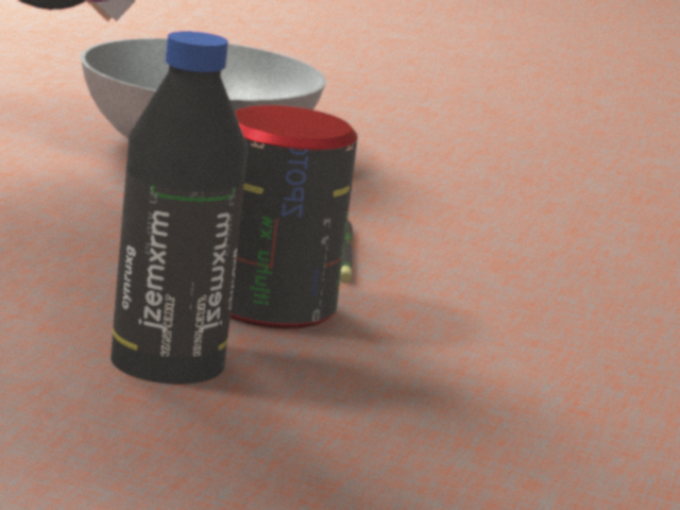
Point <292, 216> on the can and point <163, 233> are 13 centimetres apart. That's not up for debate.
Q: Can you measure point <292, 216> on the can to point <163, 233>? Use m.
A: 0.13 m
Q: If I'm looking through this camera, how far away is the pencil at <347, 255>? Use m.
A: 1.363 m
